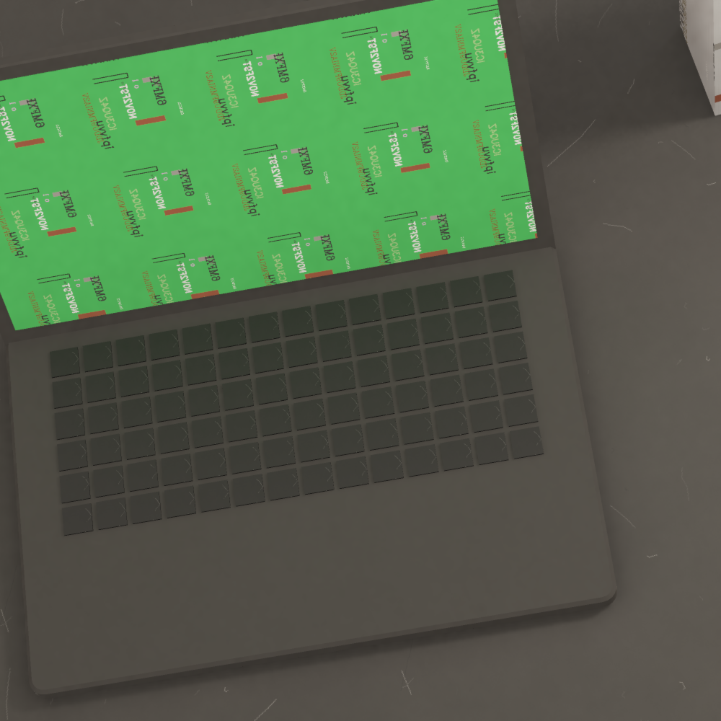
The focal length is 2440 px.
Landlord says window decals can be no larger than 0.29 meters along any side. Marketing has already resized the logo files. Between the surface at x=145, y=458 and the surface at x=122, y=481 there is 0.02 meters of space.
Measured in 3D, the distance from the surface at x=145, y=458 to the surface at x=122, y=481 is 0.02 meters.
